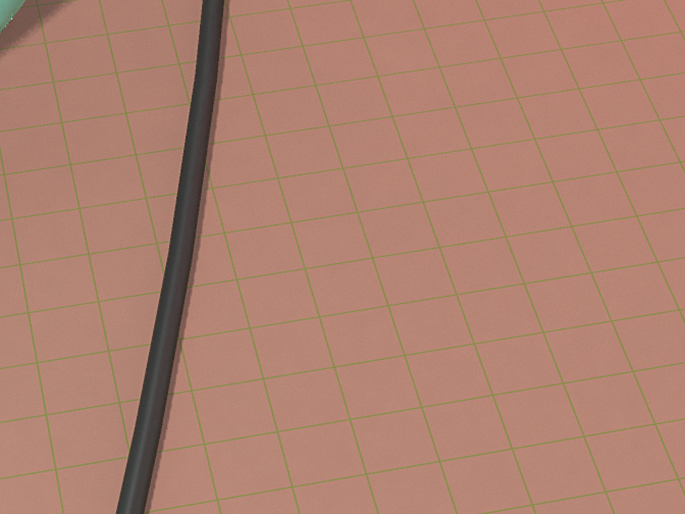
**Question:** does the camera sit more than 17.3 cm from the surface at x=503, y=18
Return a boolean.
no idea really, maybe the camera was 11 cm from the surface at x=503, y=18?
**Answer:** True.

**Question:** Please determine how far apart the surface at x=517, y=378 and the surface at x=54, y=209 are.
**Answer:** I'd say 7.9 cm.

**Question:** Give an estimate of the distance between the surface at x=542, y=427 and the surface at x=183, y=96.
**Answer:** Roughly 9.1 cm in a straight line.

